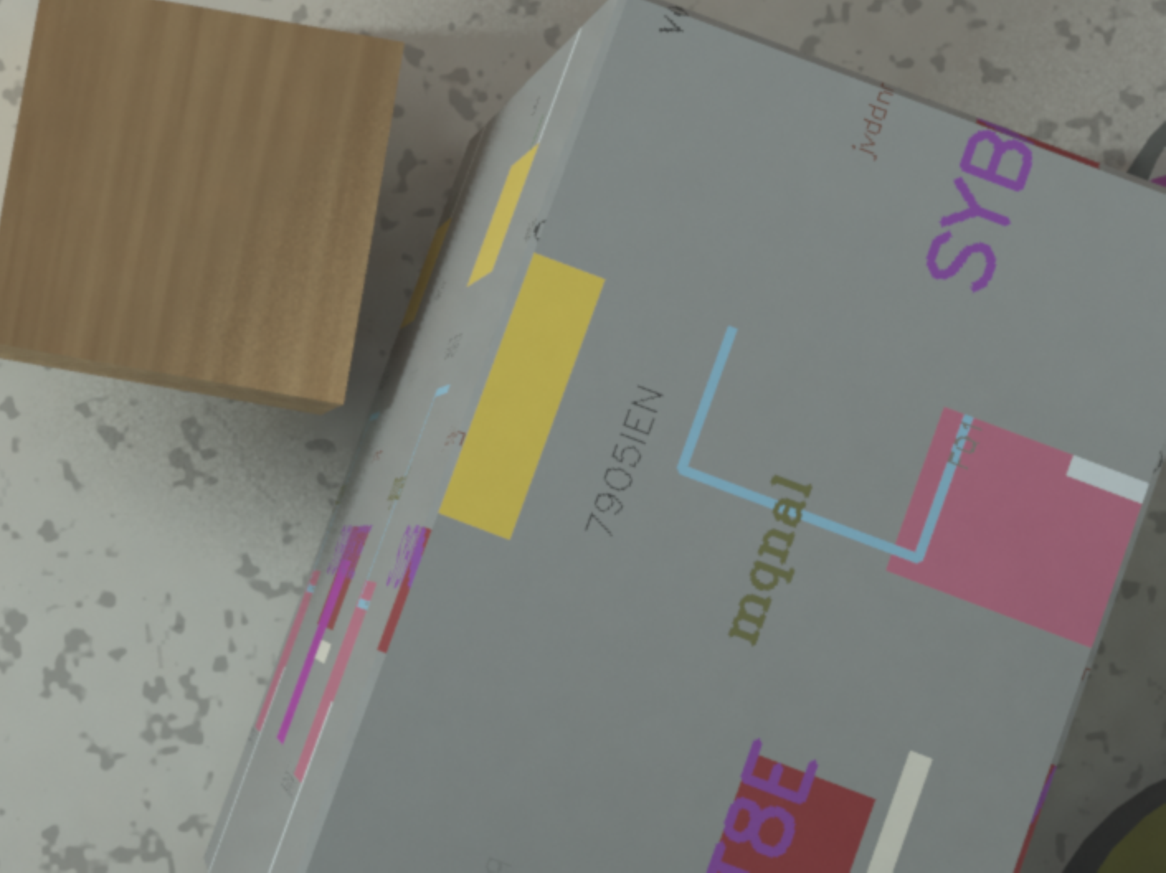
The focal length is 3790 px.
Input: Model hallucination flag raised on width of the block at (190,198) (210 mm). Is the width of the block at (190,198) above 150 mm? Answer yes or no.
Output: no
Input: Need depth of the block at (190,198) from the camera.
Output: roughly 476 mm
